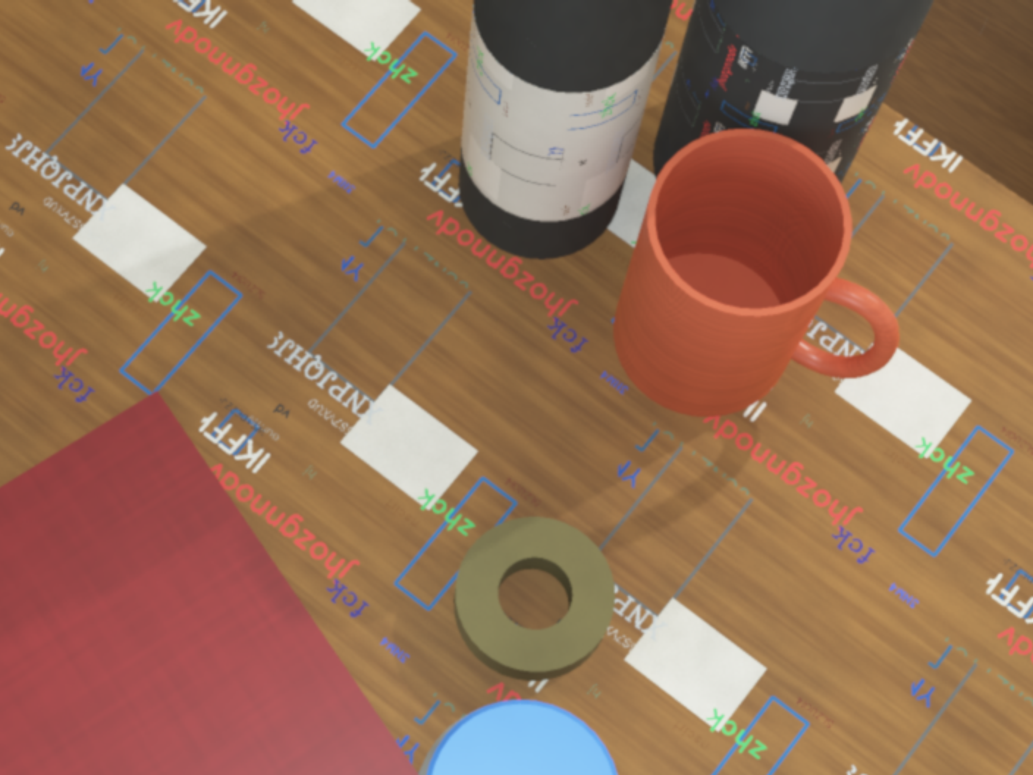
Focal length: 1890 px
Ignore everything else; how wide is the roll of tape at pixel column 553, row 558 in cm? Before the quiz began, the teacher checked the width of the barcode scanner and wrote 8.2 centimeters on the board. ~6.8 cm
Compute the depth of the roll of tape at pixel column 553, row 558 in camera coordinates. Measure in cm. ~81 cm
